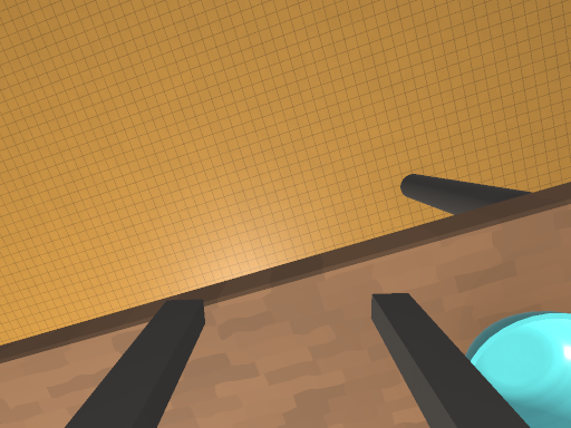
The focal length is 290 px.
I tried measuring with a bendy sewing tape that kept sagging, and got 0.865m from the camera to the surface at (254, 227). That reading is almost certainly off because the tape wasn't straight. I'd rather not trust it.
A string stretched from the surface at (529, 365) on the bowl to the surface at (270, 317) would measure 0.152m.
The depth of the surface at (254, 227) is 1.141m.
